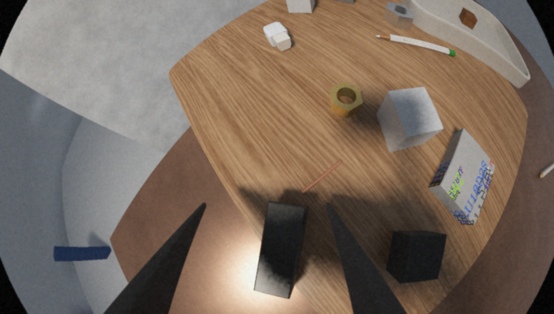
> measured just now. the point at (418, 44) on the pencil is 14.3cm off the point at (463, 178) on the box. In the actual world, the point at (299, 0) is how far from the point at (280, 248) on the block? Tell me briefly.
24.4cm
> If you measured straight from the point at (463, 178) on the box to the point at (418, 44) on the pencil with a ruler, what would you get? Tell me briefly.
14.3cm
